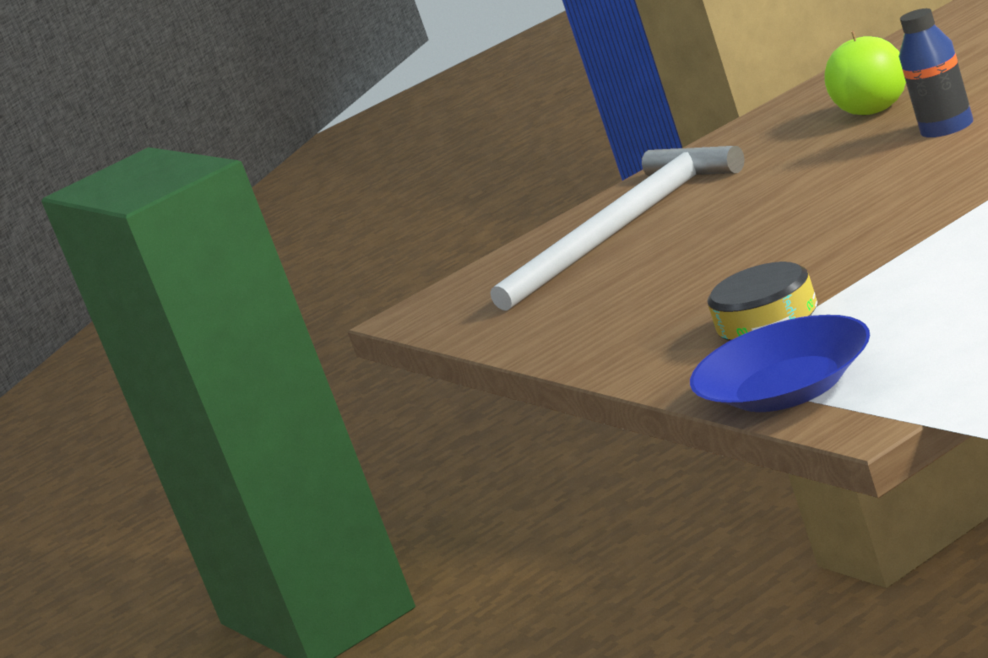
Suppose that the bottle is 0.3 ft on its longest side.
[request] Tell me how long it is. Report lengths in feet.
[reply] 0.3
